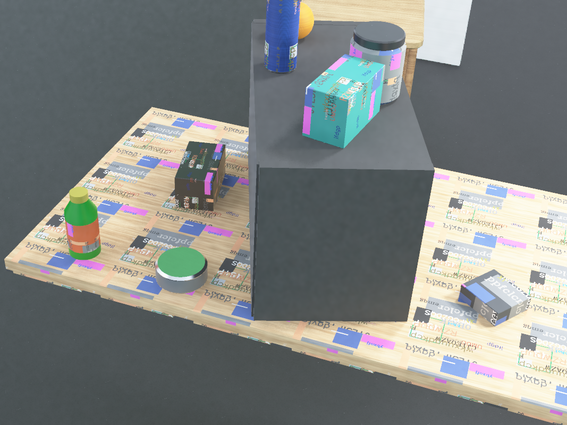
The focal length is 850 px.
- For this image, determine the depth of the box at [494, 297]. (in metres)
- 1.36 m
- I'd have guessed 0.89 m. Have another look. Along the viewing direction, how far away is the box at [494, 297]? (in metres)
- 1.36 m
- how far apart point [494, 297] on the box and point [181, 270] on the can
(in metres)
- 0.5 m
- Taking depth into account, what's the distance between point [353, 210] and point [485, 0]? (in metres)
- 3.45 m
